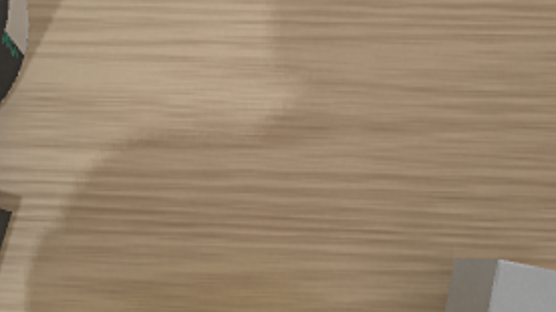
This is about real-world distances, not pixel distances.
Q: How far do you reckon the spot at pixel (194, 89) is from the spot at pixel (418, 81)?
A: Around 6.7 cm.
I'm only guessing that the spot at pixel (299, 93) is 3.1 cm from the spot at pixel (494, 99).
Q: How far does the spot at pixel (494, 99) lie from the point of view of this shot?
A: Around 24.3 cm.
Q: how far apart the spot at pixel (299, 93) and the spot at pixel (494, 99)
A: Around 5.8 cm.
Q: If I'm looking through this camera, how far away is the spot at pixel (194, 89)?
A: Around 23.1 cm.
